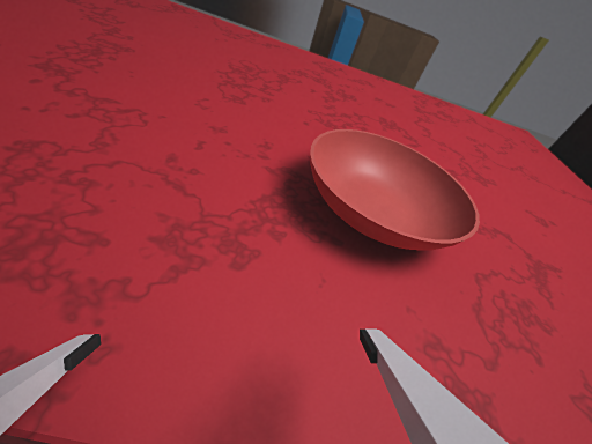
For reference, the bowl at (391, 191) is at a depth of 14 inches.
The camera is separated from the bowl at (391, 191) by 14 inches.
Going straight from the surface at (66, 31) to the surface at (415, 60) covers 106 inches.
